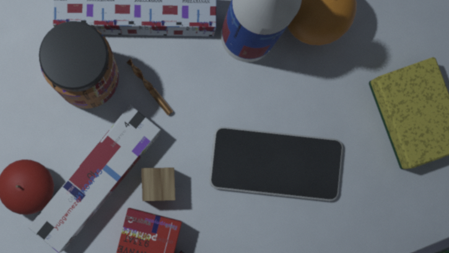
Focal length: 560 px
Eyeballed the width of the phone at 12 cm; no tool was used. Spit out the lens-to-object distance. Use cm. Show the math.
Physical span ≈ 7.5 cm
Edges: (272, 195), (279, 132)
Span in pixels = √((279 - 272)² + (195 - 132)²) = 63 px
Distance from the camera = focal length · physical span / span in pixels = 560 · 7.5 / 63 = 66.7 cm
